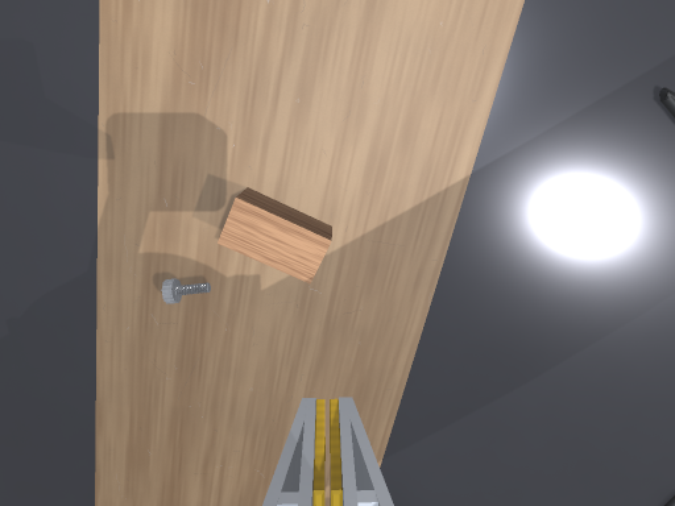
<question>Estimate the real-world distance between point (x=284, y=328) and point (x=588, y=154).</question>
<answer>About 20 cm.</answer>
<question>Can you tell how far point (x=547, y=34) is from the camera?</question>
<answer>About 20.2 cm.</answer>
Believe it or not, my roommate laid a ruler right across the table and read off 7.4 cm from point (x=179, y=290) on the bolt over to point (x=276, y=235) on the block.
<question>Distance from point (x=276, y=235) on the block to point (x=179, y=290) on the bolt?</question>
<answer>7.4 cm.</answer>
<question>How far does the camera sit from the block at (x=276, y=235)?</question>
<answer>About 20.6 cm.</answer>
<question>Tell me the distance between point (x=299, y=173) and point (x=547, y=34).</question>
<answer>About 14.2 cm.</answer>
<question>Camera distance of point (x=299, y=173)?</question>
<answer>About 22.3 cm.</answer>
